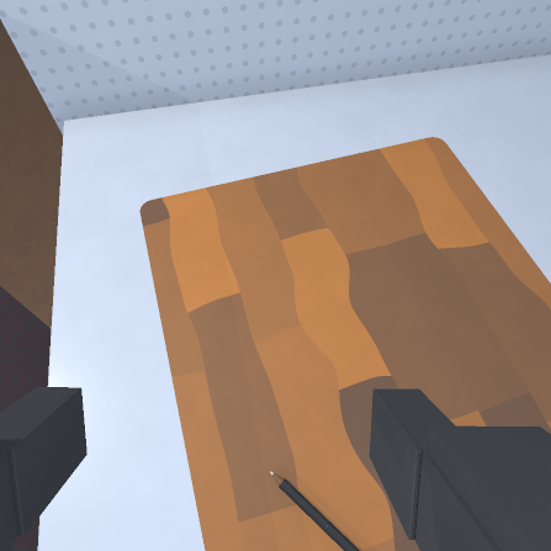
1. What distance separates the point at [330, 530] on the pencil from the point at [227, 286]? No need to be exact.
About 23 centimetres, straight-line.
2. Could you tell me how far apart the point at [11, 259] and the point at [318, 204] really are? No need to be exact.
106 centimetres or so.
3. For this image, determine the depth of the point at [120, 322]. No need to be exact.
Somewhere near 37 centimetres.
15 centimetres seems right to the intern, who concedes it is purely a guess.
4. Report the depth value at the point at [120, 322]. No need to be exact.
It's 37 centimetres away.
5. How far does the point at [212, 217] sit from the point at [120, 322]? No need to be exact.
About 15 centimetres apart.
